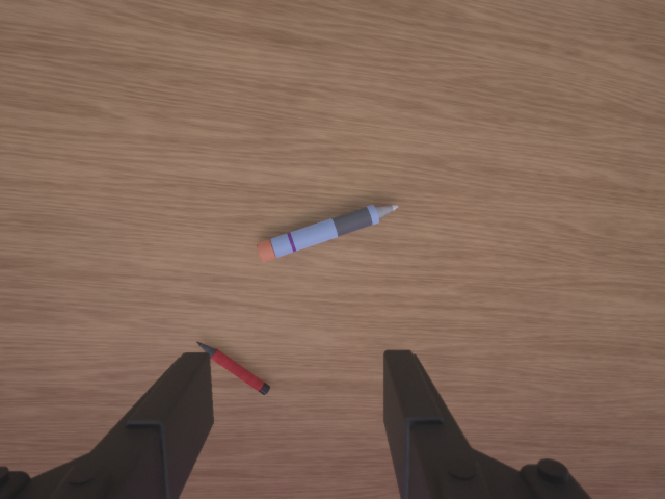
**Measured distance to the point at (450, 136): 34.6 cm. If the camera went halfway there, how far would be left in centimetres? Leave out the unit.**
17.3

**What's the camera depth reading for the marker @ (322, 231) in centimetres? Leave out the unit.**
33.1

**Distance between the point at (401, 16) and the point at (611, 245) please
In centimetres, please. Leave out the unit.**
27.2

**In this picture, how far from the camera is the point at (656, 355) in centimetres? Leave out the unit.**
43.9

